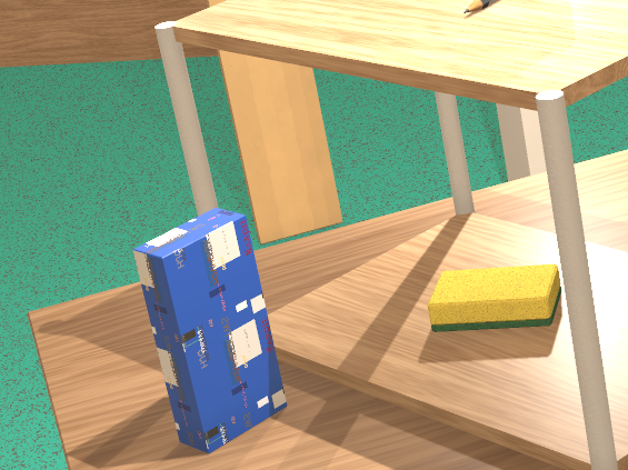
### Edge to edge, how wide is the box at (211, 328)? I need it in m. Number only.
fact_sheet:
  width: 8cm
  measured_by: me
0.08

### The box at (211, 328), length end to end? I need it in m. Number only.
0.15

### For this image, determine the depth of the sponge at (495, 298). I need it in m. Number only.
1.36

